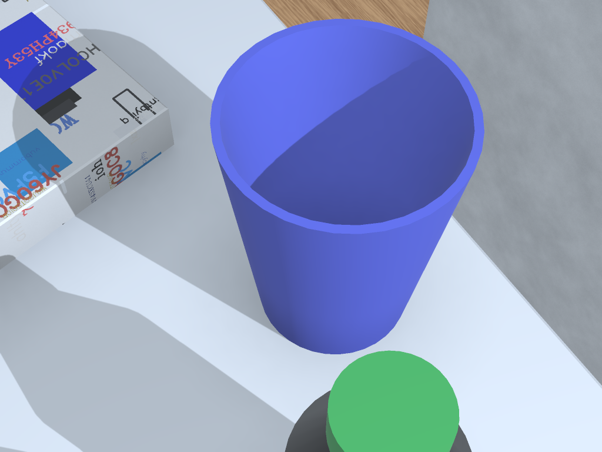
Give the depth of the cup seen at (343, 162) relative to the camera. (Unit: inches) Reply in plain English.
The depth of the cup seen at (343, 162) is 14.5 in.

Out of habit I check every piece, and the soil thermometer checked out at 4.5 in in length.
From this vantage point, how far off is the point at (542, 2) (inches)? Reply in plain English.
The point at (542, 2) sits 32.5 in from the camera.

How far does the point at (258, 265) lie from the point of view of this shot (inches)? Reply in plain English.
The point at (258, 265) is at a depth of 12.9 in.

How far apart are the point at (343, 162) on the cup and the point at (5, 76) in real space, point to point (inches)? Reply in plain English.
The Euclidean distance from the point at (343, 162) on the cup to the point at (5, 76) measures 6 in.

